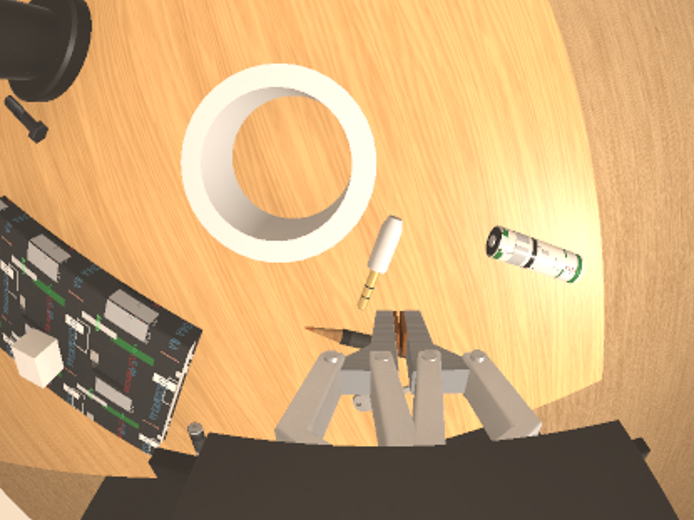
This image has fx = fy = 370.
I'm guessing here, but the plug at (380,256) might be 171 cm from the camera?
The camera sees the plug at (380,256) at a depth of 22 cm.
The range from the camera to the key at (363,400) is 27 cm.
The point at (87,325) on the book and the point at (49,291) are 5 cm apart.
